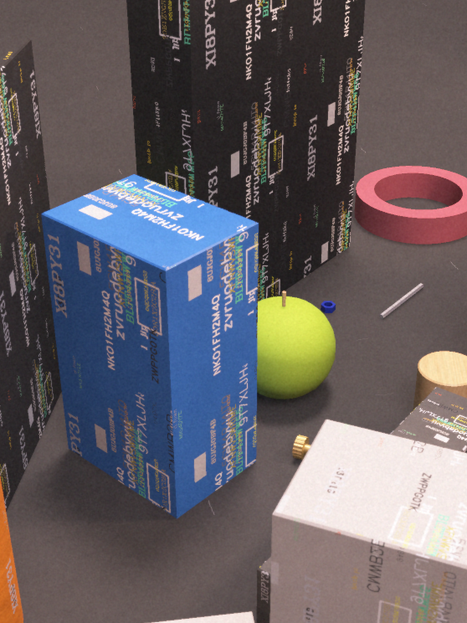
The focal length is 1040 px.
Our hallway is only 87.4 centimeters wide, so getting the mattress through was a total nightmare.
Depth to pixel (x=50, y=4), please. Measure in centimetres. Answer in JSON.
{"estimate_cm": 152}
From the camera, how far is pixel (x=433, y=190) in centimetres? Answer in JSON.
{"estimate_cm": 94.4}
